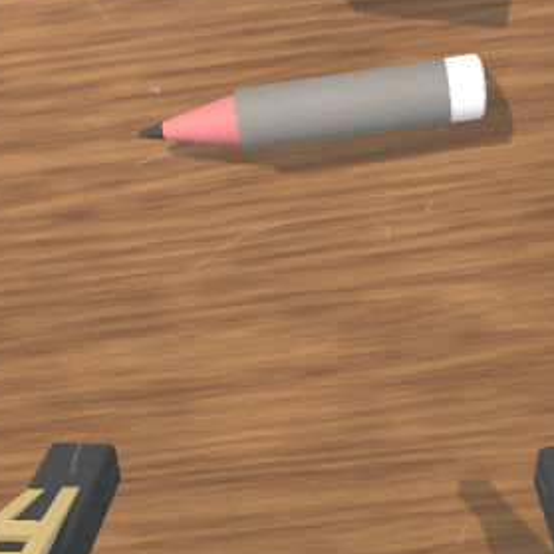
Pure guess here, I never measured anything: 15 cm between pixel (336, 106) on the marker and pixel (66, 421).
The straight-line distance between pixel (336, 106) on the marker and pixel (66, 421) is 16.5 cm.
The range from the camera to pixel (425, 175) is 22.6 cm.
